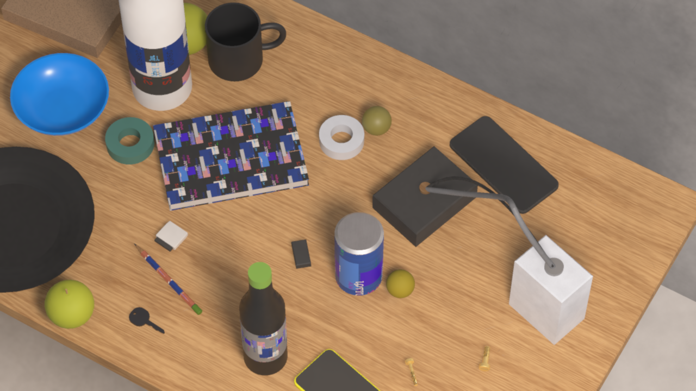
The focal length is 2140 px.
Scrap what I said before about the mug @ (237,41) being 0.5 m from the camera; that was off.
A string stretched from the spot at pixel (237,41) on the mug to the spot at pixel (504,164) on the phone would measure 0.4 m.
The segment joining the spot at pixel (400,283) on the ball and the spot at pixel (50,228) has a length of 0.5 m.
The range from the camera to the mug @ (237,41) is 3.2 m.
